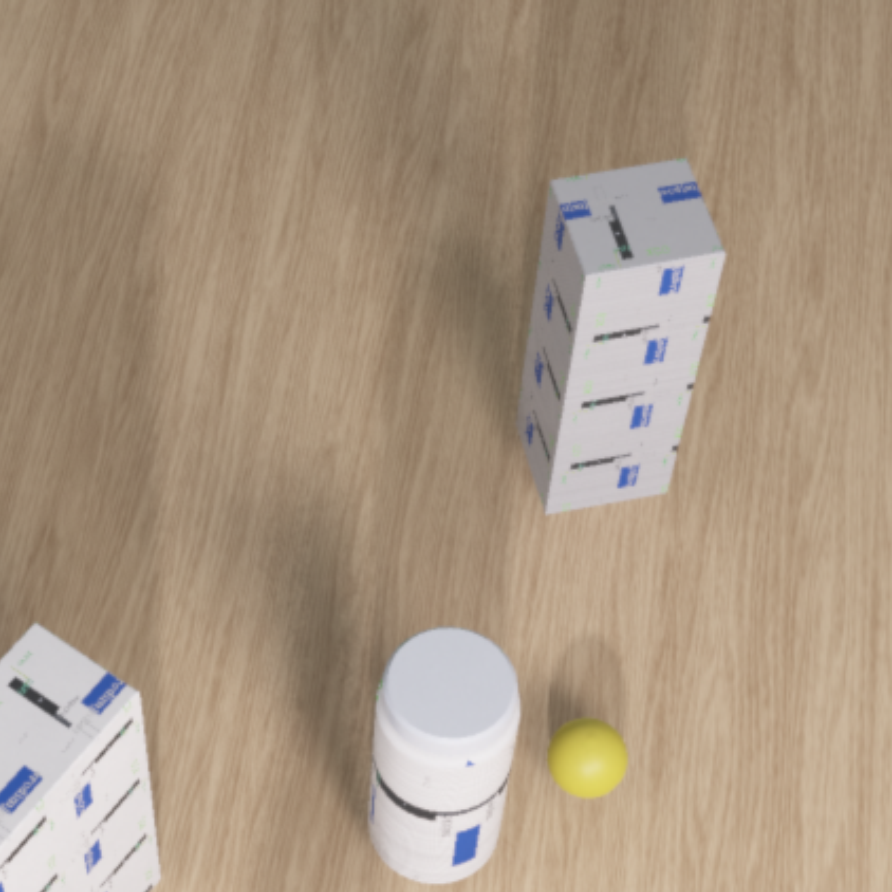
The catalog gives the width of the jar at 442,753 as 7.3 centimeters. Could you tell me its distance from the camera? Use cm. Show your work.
True span: about 7.3 cm, as given
Edge pixels: (373, 748), (510, 762)
Apparent span = sqrt((510 - 373)^2 + (762 - 748)^2) = 138 px
Focal length: about 2320 px
Distance from the camera = focal length * true span / apparent span = 2320 * 7.3 / 138 = 122.7 cm
